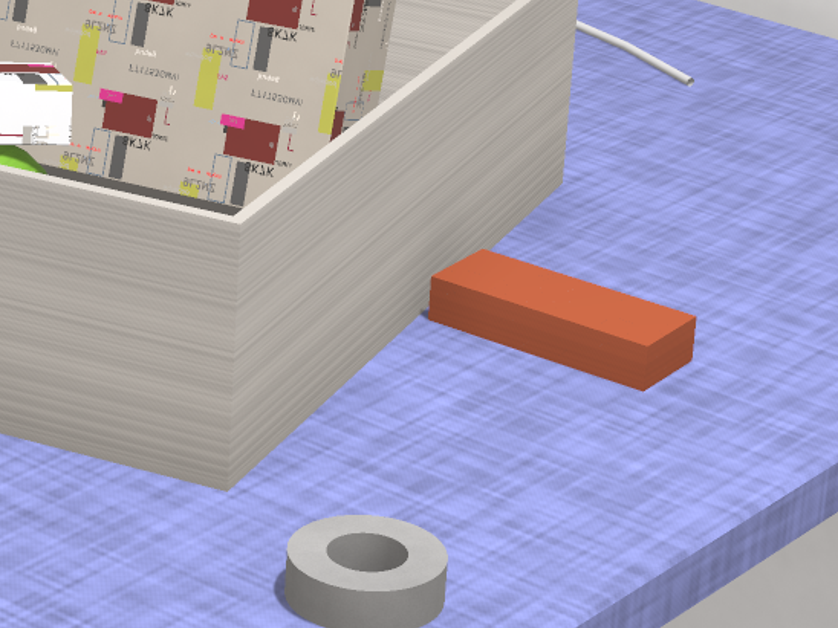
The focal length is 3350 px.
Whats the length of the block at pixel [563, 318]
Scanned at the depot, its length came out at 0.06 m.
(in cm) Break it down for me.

Physical size = 6.0 cm, as given
There's nothing to calculate: the length is 6.0 cm.
